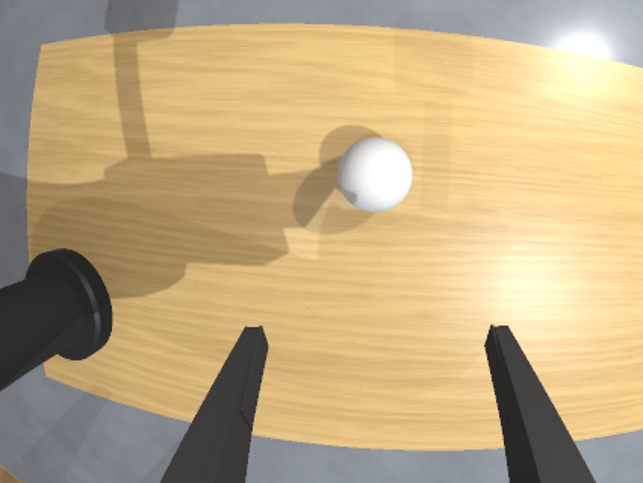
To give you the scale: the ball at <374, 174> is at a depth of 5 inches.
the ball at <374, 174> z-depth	5 inches.
